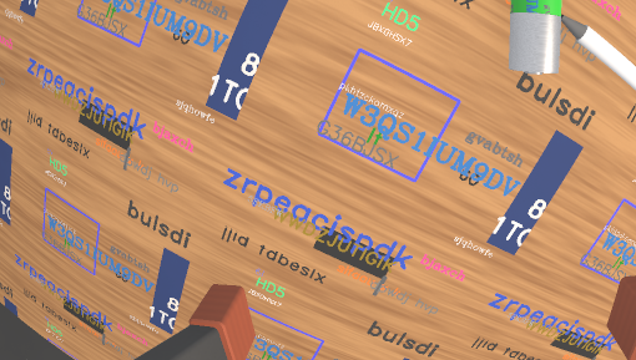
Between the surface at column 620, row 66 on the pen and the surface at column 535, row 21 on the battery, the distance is 0.062 m.
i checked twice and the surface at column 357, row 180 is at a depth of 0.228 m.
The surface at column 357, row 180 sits 0.228 m from the camera.
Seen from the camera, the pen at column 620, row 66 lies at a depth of 0.168 m.
